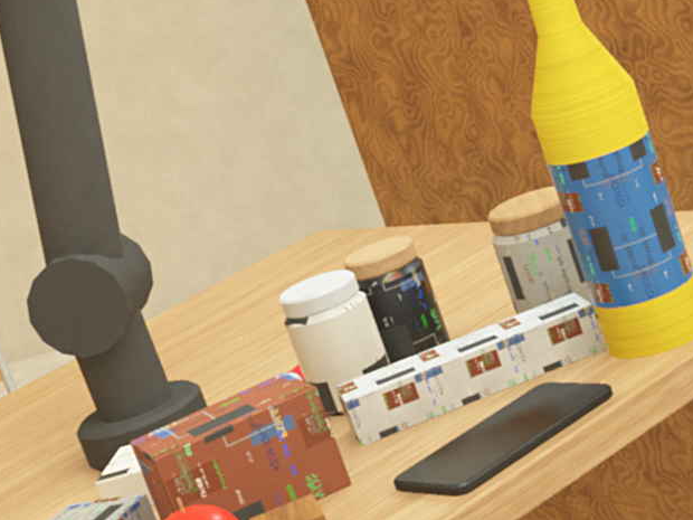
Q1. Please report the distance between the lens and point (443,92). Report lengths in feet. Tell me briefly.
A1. Its depth is about 7.2 feet.

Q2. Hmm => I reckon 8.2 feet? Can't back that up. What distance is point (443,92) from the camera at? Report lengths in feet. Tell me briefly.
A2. Around 7.2 feet.

